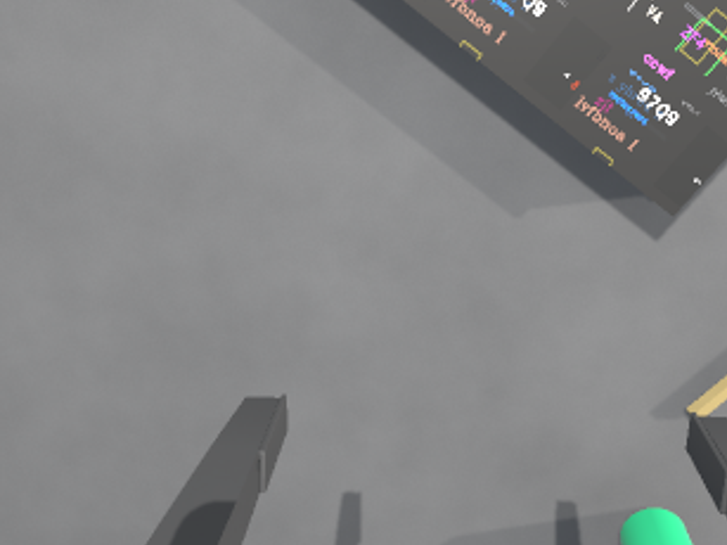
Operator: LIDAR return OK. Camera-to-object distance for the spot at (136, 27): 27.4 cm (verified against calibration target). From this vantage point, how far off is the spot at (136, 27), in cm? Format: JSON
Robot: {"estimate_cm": 27.4}
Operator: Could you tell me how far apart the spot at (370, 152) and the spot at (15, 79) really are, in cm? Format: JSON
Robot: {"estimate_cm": 12.4}
